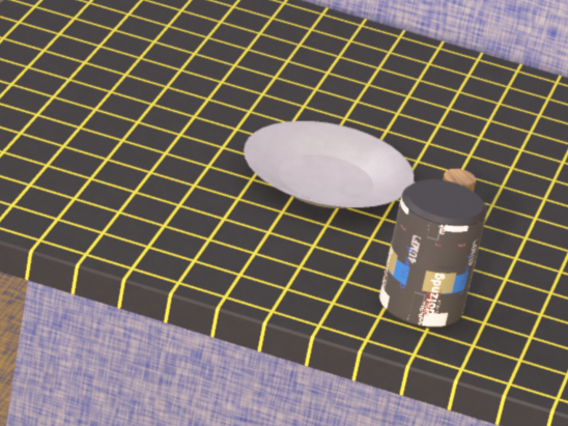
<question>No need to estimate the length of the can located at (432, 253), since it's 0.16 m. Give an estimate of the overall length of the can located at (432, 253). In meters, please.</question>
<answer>0.16 m.</answer>
